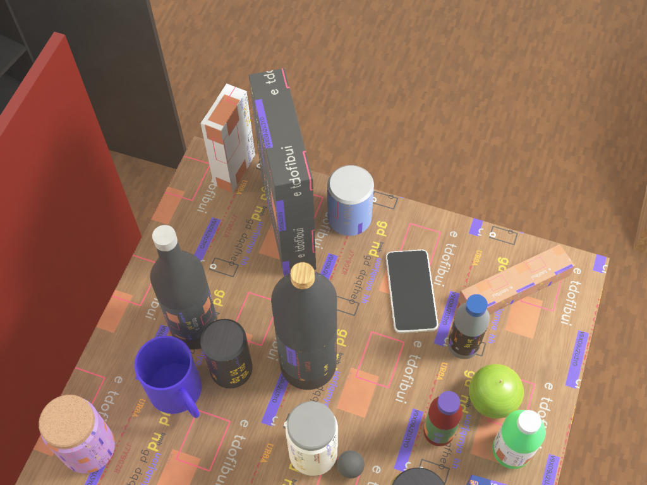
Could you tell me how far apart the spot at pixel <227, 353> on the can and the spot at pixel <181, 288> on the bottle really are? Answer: My estimate is 117 mm.
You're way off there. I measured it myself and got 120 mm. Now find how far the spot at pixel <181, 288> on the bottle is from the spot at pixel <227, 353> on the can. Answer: I get 120 mm.
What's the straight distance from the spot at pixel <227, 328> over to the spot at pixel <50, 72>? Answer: I get 556 mm.
